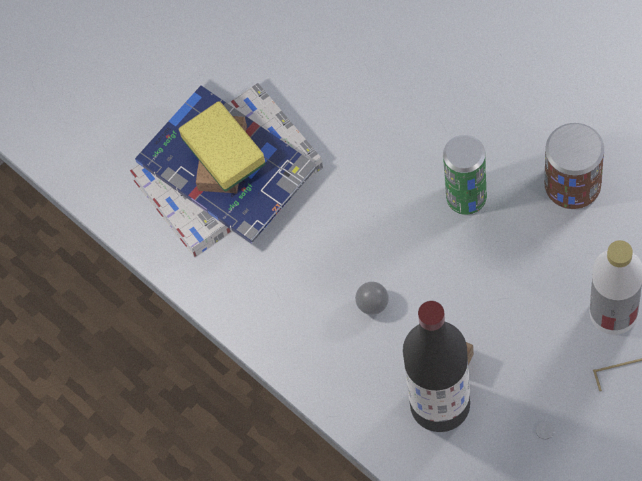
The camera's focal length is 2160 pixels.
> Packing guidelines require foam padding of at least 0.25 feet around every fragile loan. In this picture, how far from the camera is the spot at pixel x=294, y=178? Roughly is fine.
Around 9 feet
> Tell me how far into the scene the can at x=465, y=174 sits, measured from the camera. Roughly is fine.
Around 9 feet
